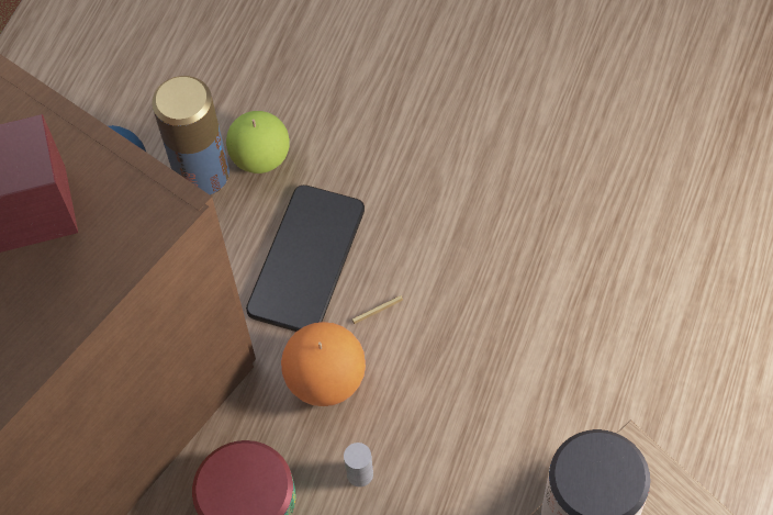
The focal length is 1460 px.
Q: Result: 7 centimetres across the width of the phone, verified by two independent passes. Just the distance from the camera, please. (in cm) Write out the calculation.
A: Real span = 7.0 cm (given)
Edges: (272, 246), (340, 272)
Apparent span = sqrt((340 - 272)^2 + (272 - 246)^2) = 73 px
Depth = focal length * real span / apparent span = 1460 * 7.0 / 73 = 140.0 cm
